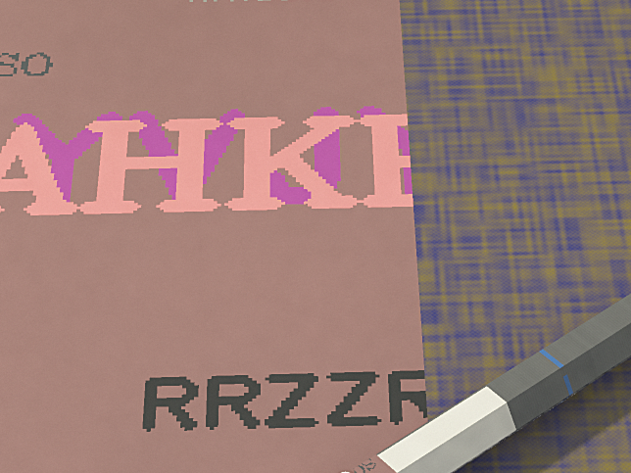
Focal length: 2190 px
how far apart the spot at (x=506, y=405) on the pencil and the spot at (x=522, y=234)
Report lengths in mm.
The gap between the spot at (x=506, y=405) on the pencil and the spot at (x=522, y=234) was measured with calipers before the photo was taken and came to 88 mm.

The spot at (x=506, y=405) on the pencil and the spot at (x=522, y=234) are 88 mm apart.

